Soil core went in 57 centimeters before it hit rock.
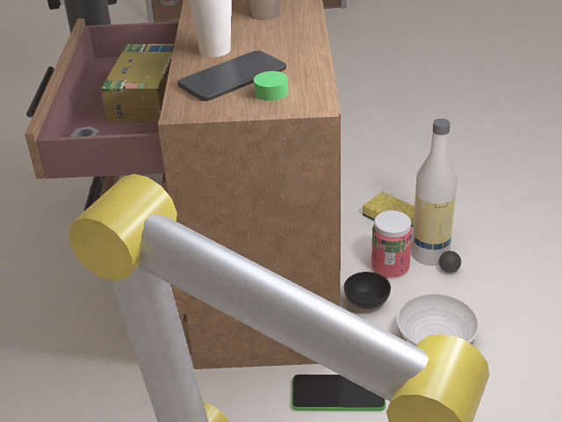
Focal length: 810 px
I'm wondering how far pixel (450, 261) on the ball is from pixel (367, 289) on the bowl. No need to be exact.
Approximately 17 centimeters.
